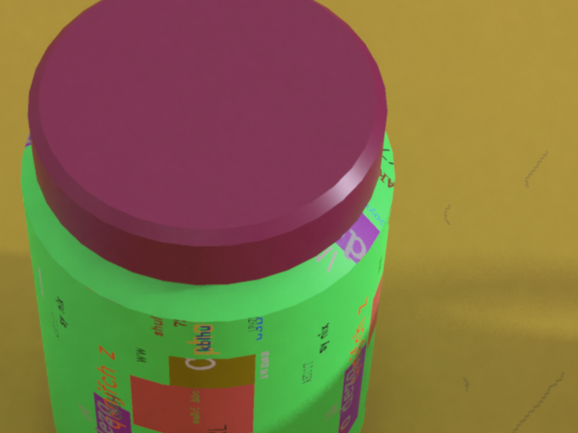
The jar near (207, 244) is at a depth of 29.7 centimeters.
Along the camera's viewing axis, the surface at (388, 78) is 45.4 centimeters out.
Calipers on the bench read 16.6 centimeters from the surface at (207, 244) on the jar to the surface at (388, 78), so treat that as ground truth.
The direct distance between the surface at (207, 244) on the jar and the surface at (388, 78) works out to 16.6 centimeters.
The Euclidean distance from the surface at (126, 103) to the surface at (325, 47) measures 3.7 centimeters.
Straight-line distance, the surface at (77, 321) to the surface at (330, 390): 5.2 centimeters.
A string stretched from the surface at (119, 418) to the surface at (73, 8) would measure 15.4 centimeters.
